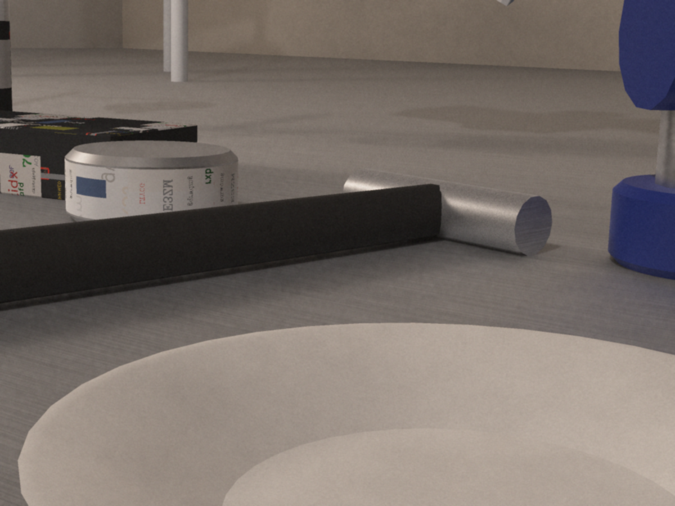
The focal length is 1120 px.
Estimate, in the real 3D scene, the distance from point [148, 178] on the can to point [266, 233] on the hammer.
10 centimeters
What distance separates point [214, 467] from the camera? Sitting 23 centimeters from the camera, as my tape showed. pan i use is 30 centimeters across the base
23 centimeters
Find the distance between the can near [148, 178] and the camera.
51 centimeters
